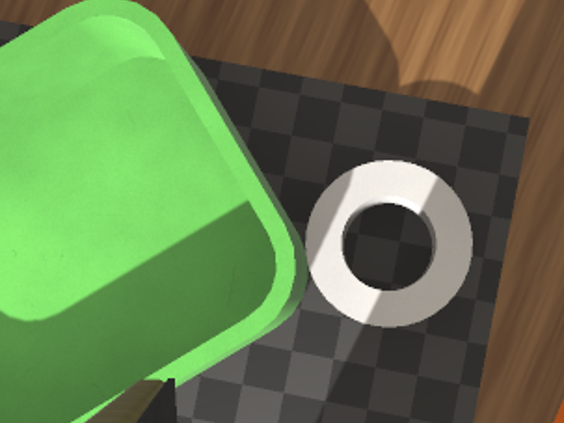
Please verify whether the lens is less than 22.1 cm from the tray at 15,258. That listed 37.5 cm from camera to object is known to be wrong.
No
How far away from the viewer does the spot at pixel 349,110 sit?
About 27.3 cm
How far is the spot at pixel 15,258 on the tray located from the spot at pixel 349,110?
About 13.2 cm
